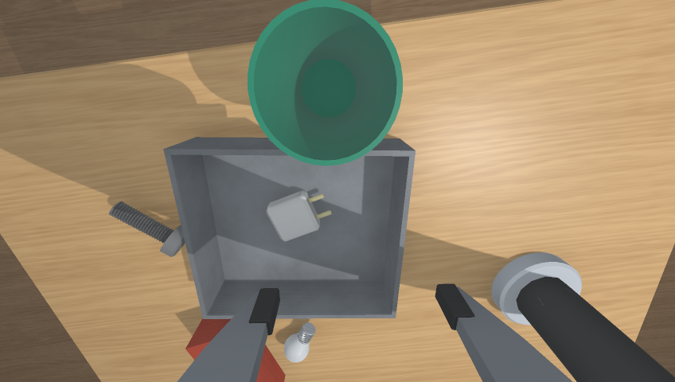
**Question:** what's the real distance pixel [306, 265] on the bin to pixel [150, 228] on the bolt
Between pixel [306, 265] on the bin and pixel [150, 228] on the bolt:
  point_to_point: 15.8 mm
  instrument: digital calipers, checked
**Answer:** I think there's been a mix-up: it looks like 15.8 cm, not 15.8 mm.

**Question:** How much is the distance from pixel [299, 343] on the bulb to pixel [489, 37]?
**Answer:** Roughly 36.1 cm

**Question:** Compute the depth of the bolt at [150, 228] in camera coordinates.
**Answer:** Roughly 25.6 cm

